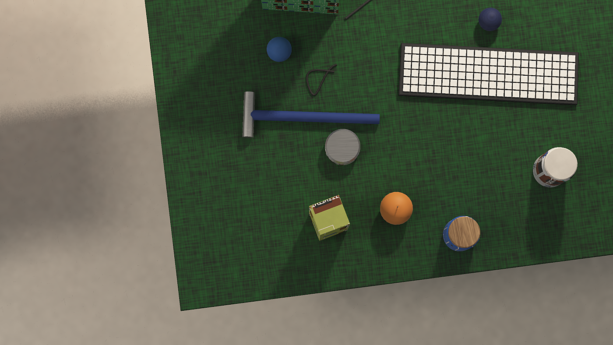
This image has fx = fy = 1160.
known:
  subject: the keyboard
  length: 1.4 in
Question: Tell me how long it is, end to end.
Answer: That 1.4 in doesn't fit this picture. I'd estimate 1.4ft.

